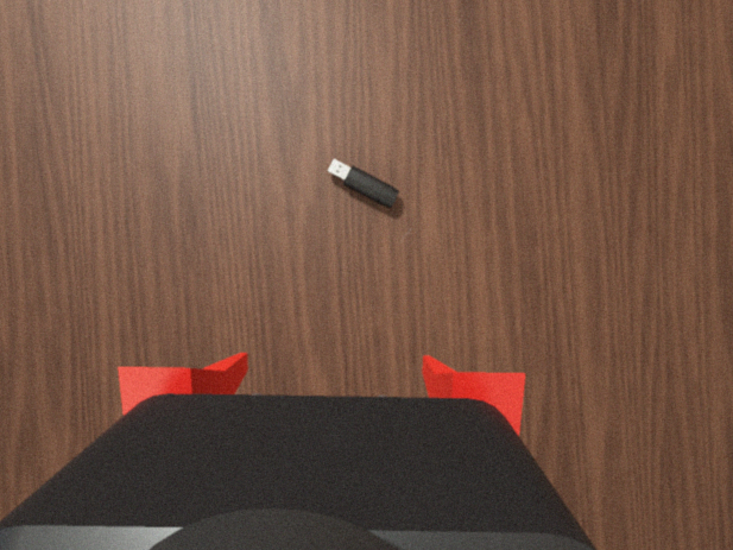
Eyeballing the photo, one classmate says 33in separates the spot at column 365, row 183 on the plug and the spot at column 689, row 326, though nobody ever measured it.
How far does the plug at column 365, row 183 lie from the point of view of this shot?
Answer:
Around 8.9in
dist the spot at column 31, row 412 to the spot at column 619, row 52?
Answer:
Around 17.3in
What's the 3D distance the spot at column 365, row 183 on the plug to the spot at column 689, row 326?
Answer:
Around 9.2in
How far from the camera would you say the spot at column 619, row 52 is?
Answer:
Around 9.5in
